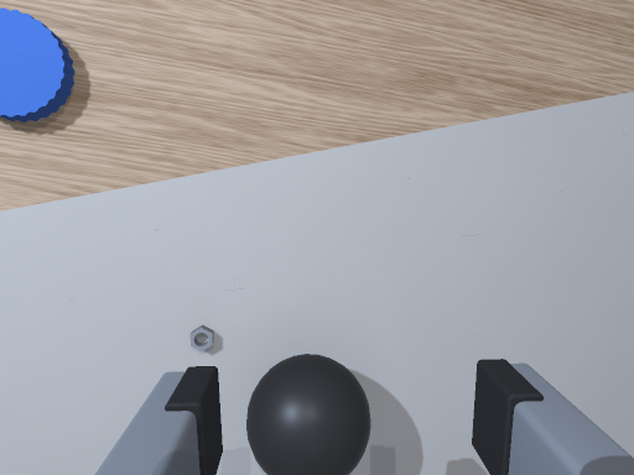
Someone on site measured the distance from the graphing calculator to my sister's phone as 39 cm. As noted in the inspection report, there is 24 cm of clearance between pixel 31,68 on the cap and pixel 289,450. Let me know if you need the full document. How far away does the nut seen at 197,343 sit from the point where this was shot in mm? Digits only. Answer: 239
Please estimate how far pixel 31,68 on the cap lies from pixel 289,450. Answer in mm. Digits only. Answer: 240
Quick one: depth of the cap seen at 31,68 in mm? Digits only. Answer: 212
